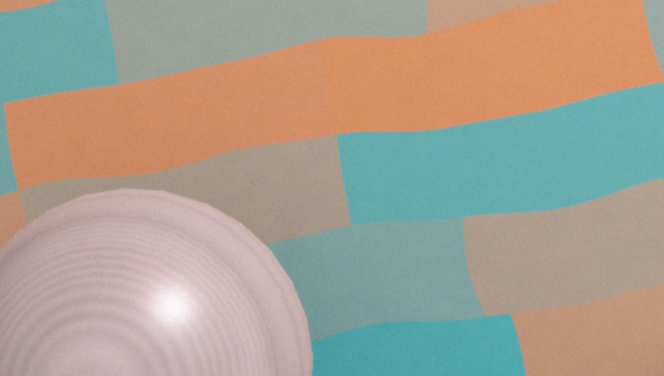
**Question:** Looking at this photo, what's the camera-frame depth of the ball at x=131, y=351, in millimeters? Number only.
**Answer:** 89

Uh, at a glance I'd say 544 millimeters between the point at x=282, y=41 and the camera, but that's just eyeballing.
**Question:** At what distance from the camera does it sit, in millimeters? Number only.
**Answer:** 130

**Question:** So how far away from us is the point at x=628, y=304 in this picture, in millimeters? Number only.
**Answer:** 129

